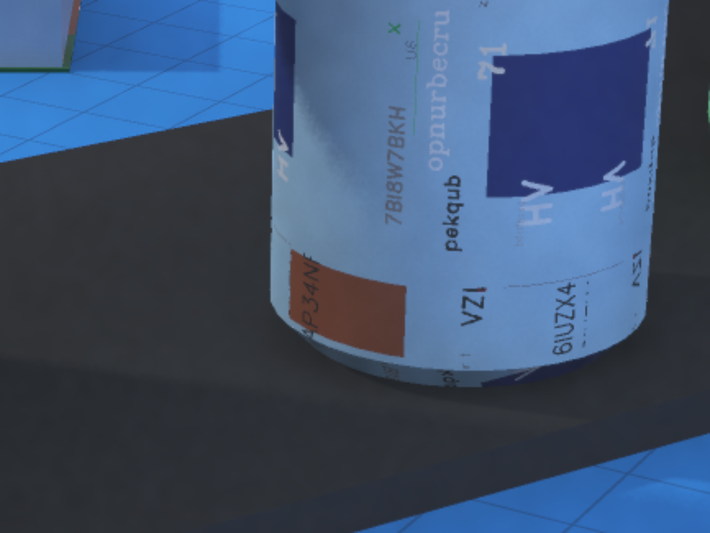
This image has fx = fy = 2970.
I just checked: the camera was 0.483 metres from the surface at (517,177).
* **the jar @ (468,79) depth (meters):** 0.476
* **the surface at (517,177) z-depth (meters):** 0.483
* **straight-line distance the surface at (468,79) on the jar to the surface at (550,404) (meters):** 0.058
